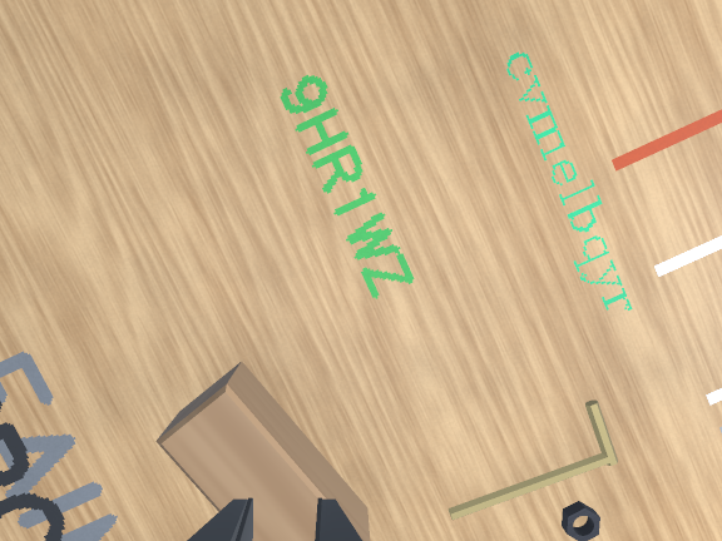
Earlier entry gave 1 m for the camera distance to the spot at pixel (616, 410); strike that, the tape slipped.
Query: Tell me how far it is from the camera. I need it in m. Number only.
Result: 0.191
